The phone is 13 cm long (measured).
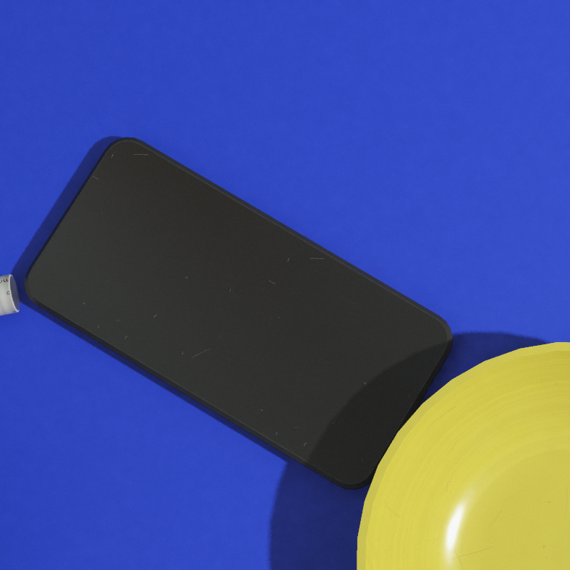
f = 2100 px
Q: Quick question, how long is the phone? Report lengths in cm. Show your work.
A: Real size ≈ 13.0 cm (given)
There's nothing to calculate: the length is 13.0 cm.
